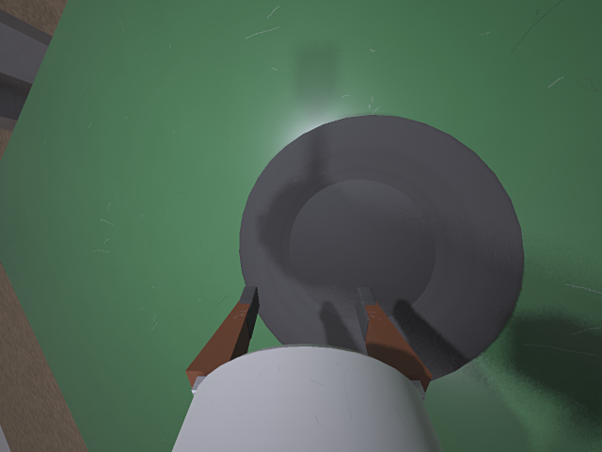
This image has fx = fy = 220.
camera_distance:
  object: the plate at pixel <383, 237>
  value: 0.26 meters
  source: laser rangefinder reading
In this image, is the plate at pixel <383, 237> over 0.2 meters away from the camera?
Yes.
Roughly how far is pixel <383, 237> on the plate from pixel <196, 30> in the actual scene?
About 0.409 meters.
